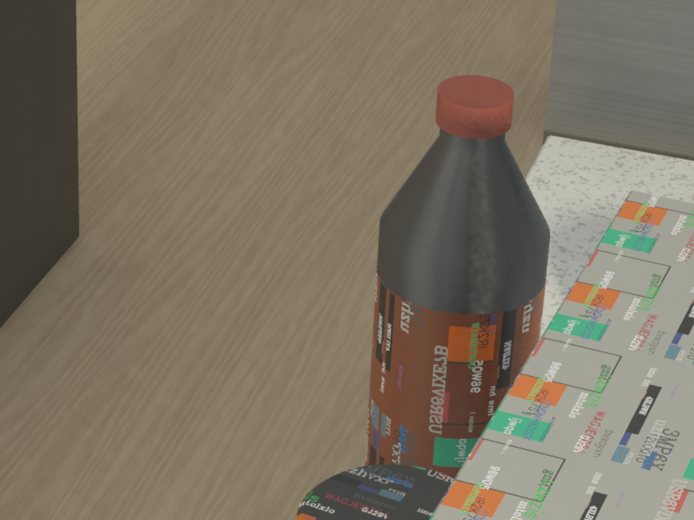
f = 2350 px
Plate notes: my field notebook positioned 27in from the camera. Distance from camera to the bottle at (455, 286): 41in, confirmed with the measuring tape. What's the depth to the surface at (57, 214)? 116in.
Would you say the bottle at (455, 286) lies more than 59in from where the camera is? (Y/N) N
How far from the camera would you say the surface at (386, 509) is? It's 36in away.
